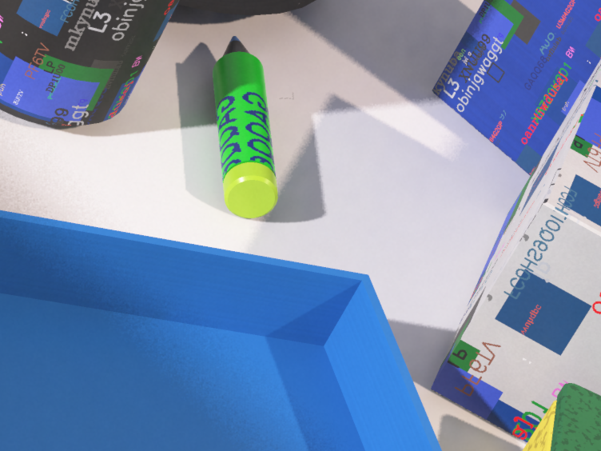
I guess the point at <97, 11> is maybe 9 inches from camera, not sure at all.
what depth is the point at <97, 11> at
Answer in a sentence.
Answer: The camera is 43.5 inches from the point at <97, 11>.
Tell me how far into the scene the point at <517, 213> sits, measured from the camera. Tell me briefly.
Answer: 45.9 inches.
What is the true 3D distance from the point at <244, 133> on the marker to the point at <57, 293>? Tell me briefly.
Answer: Roughly 4.6 inches.
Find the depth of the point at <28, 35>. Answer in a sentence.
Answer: It's roughly 43.7 inches from the lens.
